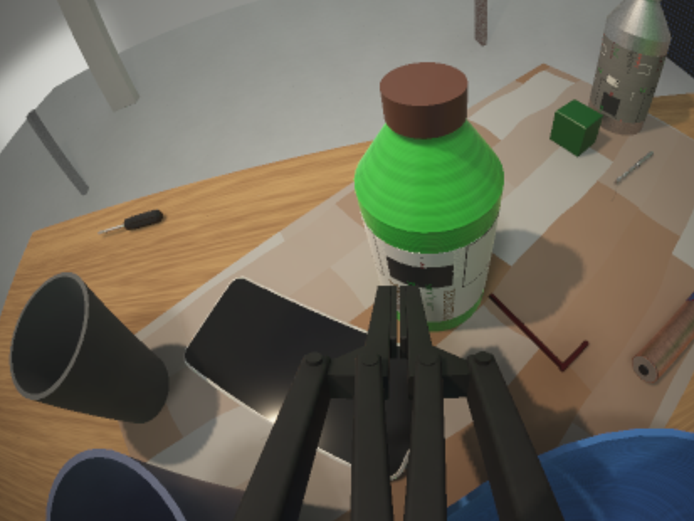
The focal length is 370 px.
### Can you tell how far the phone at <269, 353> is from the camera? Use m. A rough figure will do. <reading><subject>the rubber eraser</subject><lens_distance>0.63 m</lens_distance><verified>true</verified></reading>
Approximately 0.21 m

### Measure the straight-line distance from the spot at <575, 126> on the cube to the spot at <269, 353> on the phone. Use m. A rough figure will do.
Approximately 0.28 m

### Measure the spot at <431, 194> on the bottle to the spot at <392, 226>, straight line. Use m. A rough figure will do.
Approximately 0.02 m

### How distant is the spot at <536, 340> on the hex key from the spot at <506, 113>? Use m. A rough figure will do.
Approximately 0.22 m

